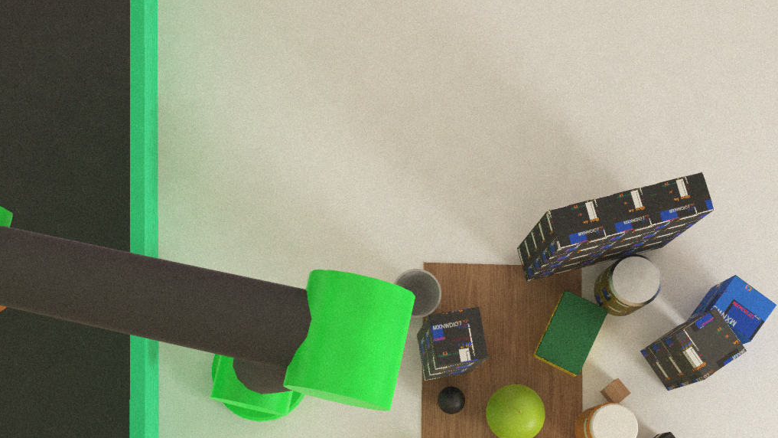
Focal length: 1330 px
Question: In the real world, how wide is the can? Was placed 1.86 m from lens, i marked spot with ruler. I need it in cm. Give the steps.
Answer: Depth = 186.0 cm (from the question)
Opposite edges: (612, 264), (643, 306)
Apparent span = √((643 - 612)² + (306 - 264)²) = 52 px
Actual span = depth · apparent span / focal length = 186.0 · 52 / 1330 = 7.3 cm
